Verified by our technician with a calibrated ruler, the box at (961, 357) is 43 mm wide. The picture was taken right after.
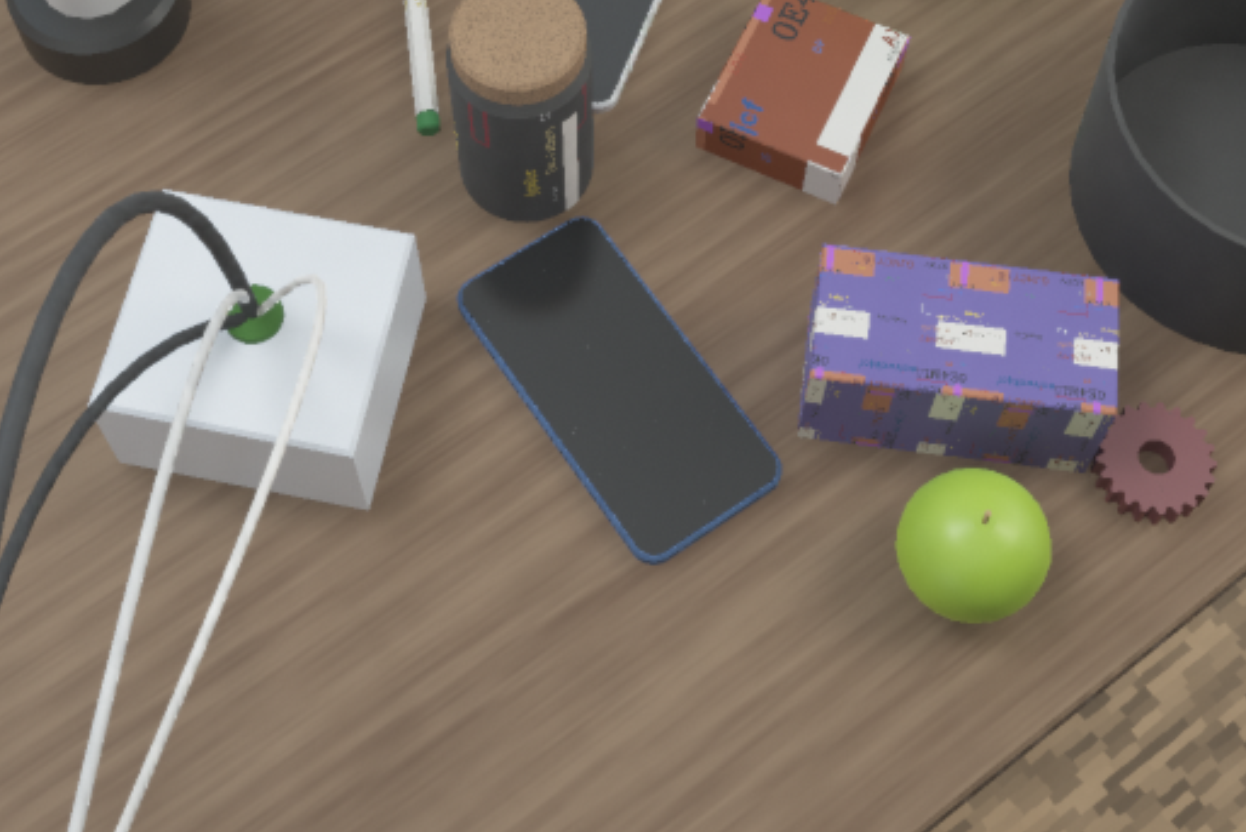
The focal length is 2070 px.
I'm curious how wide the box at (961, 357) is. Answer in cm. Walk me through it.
True size = 4.3 cm (your figure)
There's nothing to calculate: the width is 4.3 cm.
